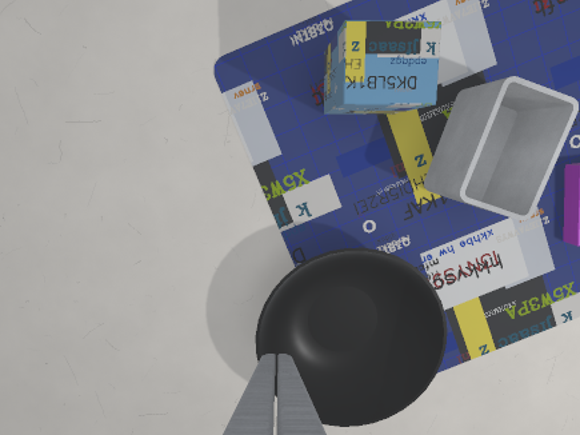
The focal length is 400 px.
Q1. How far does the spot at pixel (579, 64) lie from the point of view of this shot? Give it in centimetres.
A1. I'd estimate 37 centimeters.

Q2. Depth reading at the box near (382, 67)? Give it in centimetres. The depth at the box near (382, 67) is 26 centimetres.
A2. The camera is 26 centimeters from the box near (382, 67).

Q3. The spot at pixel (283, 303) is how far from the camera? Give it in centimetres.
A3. That's 36.3 centimeters.

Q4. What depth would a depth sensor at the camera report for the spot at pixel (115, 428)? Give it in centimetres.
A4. 39.6 centimeters from the camera.

